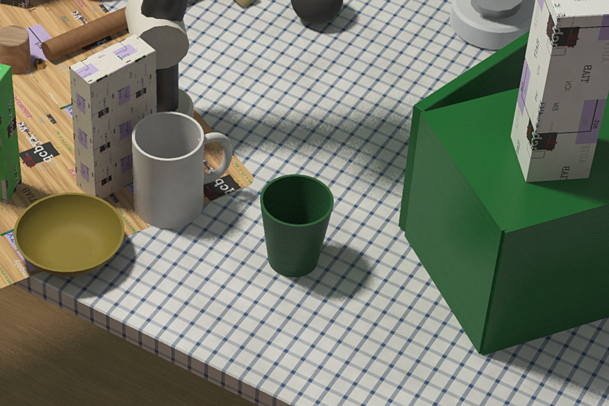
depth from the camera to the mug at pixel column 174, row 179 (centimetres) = 187
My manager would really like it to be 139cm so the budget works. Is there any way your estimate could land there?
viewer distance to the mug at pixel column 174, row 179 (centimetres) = 187
